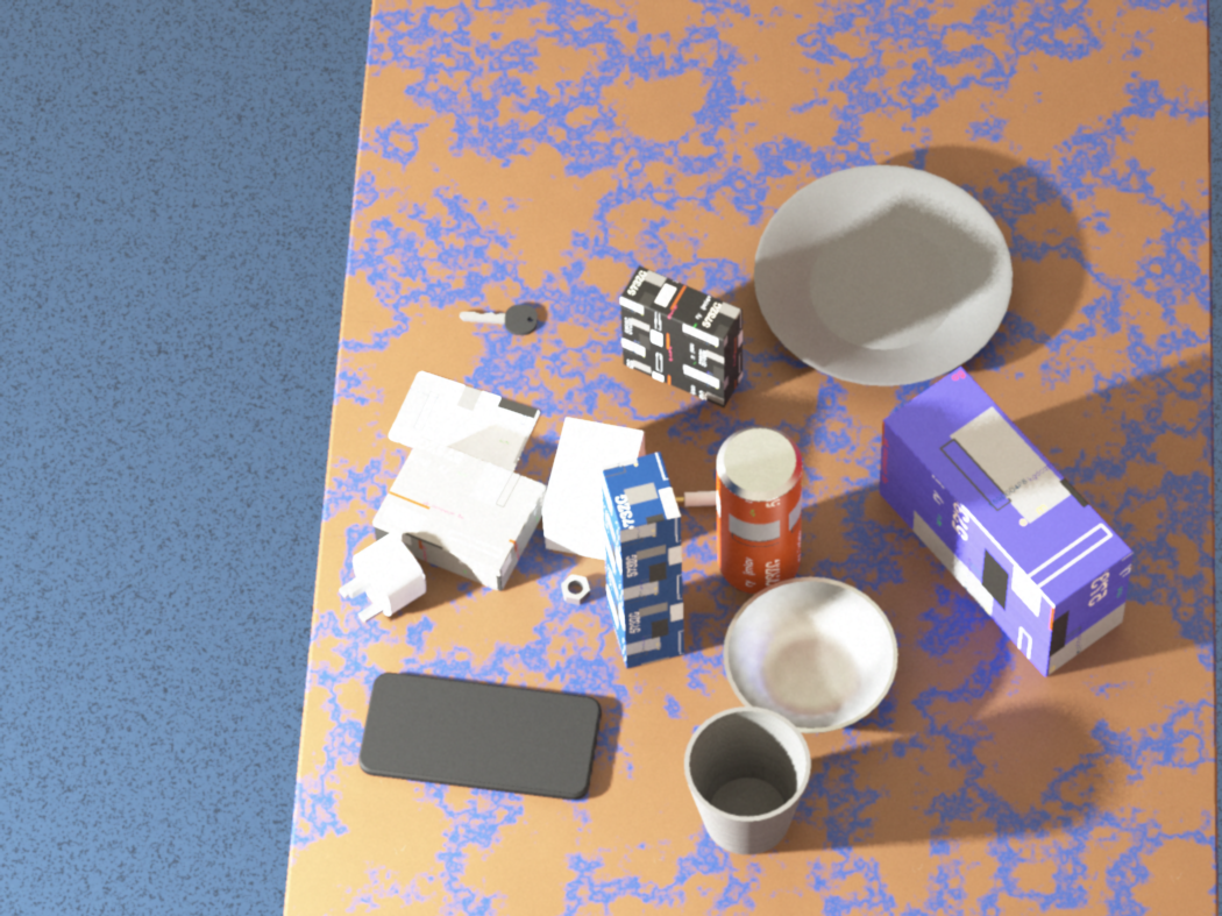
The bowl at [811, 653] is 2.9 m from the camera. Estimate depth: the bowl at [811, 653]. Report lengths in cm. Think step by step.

Depth ≈ 290.0 cm (given)
No estimate is needed, so the answer is 290.0 cm.
